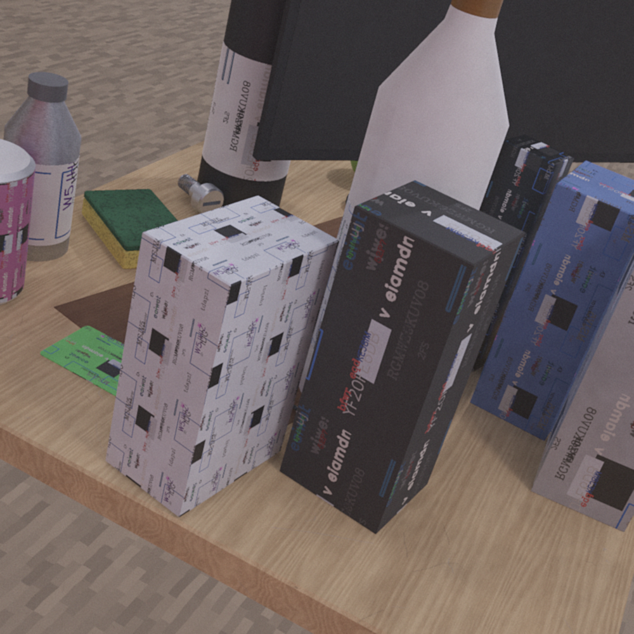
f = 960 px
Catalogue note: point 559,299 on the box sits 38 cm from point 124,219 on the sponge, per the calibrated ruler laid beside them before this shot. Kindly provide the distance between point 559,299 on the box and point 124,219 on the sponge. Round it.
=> 38 cm
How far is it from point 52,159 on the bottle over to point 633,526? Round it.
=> 52 cm
